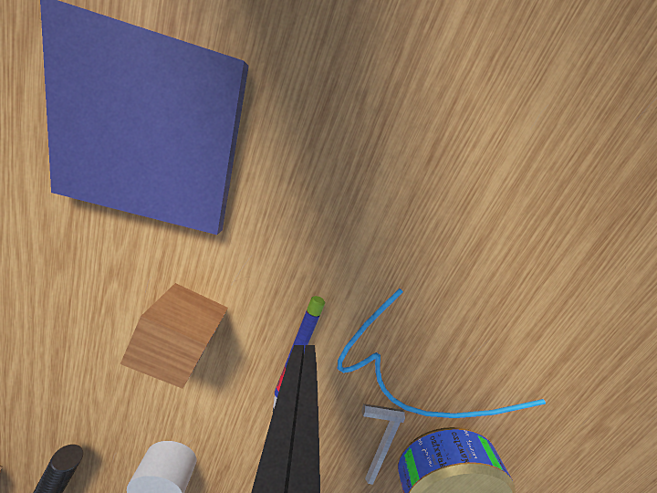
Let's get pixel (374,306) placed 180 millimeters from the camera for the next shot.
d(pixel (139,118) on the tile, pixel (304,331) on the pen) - 153 millimeters
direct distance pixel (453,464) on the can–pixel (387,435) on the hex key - 49 millimeters
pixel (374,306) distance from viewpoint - 194 millimeters
